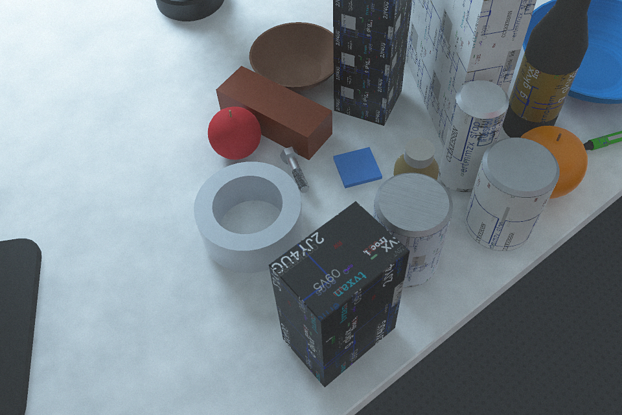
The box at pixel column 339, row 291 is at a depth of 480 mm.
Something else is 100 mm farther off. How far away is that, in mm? 580 mm.
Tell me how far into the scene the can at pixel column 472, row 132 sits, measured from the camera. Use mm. 630 mm.
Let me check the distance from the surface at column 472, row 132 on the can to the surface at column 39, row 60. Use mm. 612 mm.
